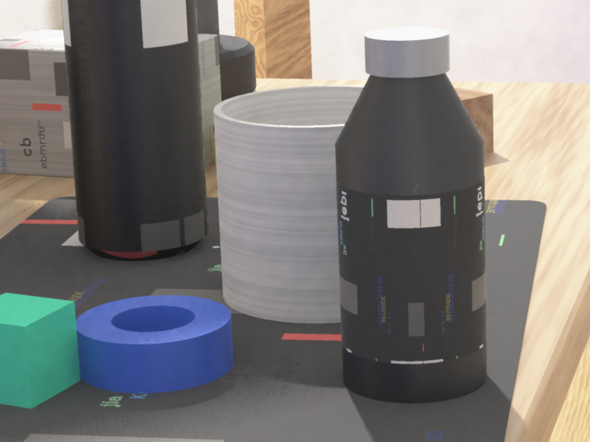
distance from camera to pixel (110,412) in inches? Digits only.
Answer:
24
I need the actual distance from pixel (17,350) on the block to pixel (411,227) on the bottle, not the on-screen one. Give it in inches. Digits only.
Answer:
6
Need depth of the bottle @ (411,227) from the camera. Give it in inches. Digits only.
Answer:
24
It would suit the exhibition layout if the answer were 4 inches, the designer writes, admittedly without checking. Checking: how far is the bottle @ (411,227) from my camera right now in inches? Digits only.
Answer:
24
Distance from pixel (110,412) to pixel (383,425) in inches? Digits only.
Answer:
4
